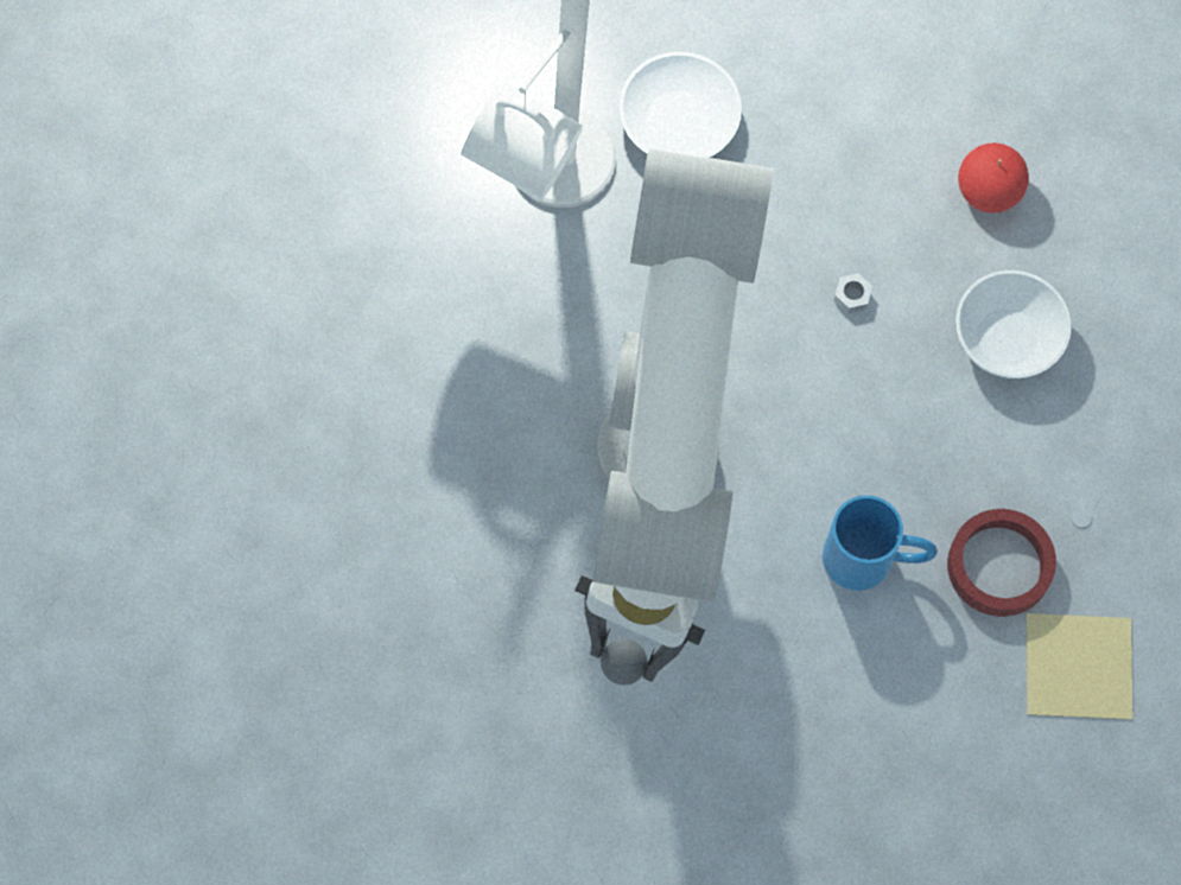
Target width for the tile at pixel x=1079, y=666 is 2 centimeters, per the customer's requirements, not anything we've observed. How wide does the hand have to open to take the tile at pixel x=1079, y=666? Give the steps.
Depth: about 317.7 cm
Endpoints: (1027, 666), (1131, 666)
Apparent size = 1131 - 1027 = 104 px
Focal length: about 3420 px
Actual size = depth * apparent size / focal length = 317.7 * 104 / 3420 = 9.7 cm
